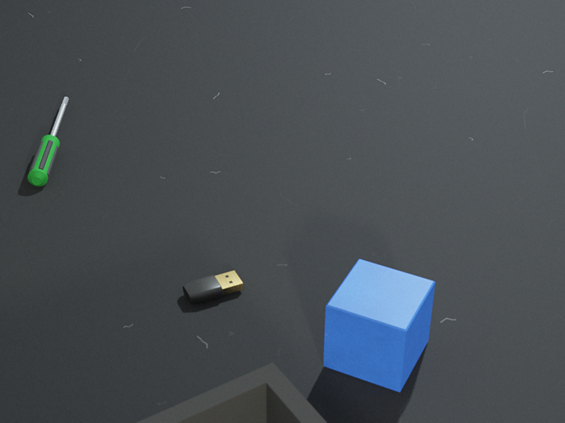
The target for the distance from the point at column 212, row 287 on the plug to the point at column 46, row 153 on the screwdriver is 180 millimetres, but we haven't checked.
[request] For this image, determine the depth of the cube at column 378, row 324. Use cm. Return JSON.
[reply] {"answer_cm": 45.2}
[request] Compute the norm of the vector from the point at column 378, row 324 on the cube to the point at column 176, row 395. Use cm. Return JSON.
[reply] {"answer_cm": 10}
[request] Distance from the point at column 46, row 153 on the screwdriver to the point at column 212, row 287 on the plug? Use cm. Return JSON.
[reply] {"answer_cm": 16.5}
